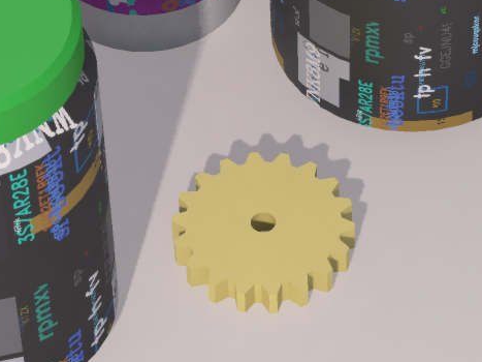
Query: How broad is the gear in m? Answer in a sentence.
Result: I'd put it at 0.048m.
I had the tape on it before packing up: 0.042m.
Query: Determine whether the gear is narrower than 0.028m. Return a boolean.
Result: false
